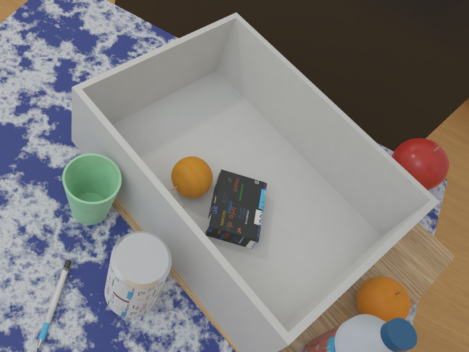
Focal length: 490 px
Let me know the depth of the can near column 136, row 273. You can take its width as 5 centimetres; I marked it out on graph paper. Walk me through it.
True span = 5.0 cm, as given
Endpoints: (109, 261), (161, 287)
Apparent span = sqrt((161 - 109)^2 + (287 - 261)^2) = 58 px
Distance = focal length * true span / apparent span = 490 * 5.0 / 58 = 42.2 cm
